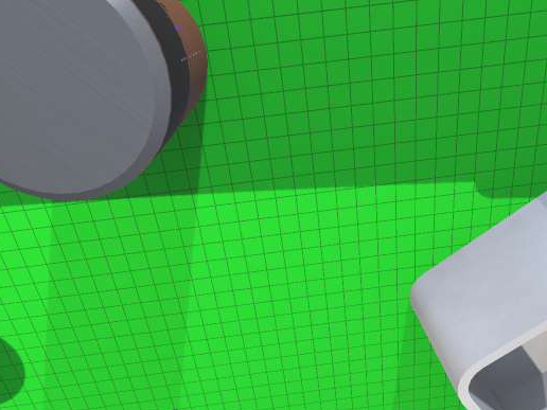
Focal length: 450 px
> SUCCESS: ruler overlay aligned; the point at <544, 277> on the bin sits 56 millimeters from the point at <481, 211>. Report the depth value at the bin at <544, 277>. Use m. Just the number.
0.2
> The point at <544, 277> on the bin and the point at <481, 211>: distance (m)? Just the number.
0.056
